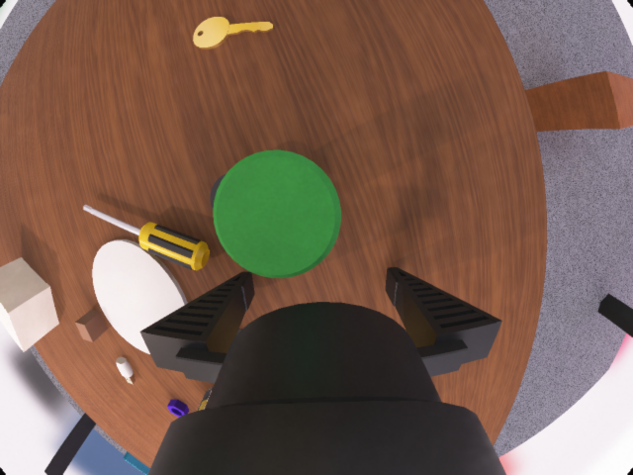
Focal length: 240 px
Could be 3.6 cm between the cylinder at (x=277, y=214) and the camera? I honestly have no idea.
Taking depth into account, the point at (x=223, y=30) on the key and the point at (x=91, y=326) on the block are 24.3 cm apart.
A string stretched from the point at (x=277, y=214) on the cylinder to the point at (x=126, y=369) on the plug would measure 24.5 cm.
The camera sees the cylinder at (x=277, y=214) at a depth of 4.7 cm.
